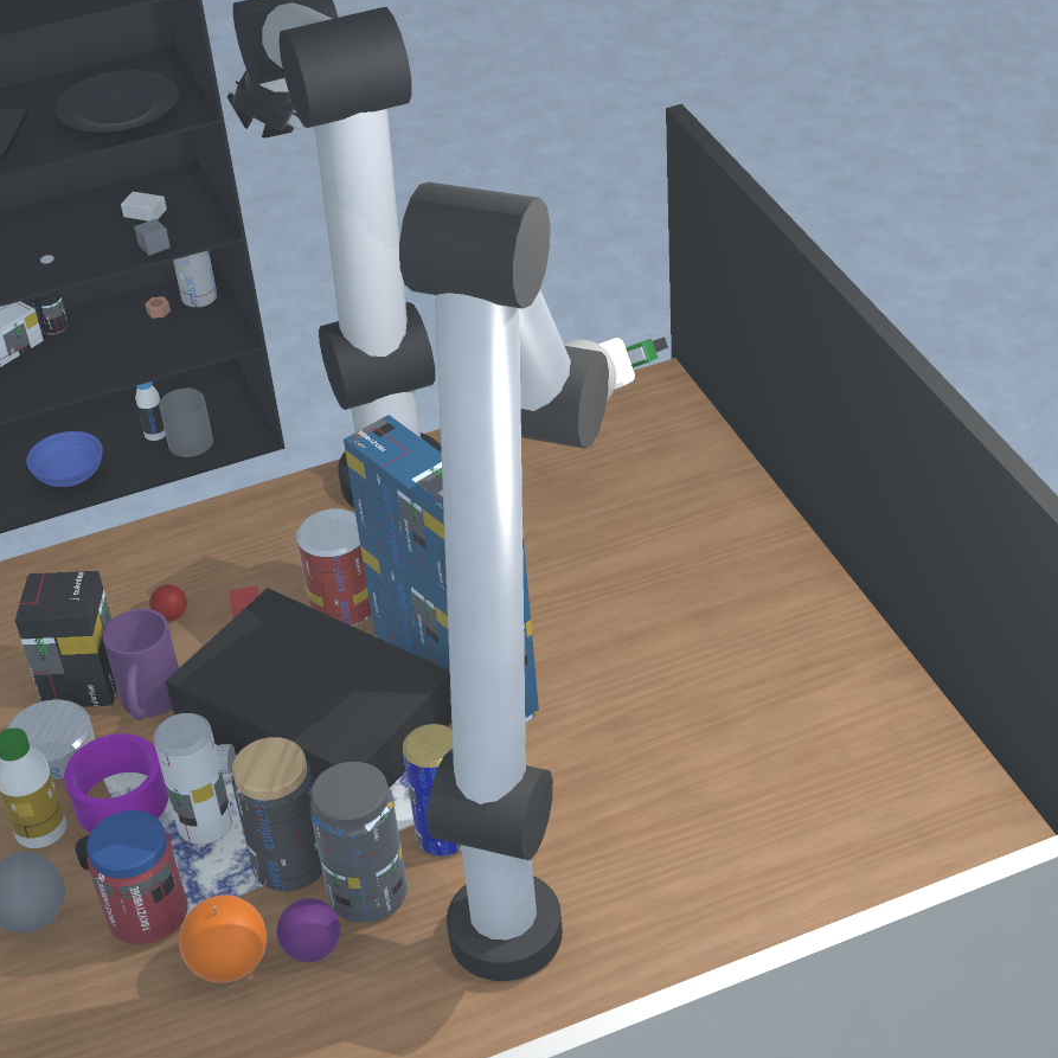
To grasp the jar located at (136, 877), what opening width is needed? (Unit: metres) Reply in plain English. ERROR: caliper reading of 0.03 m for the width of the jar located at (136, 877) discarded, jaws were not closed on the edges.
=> The jar located at (136, 877) has a width of 0.07 m.
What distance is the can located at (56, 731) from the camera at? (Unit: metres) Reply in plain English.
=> The scene depth at the can located at (56, 731) is 2.03 m.
